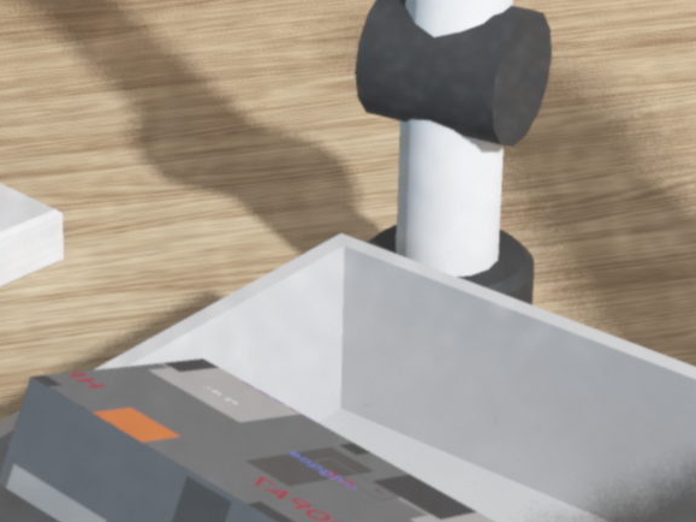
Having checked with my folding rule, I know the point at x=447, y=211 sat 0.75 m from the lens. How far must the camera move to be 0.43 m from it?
0.32 m
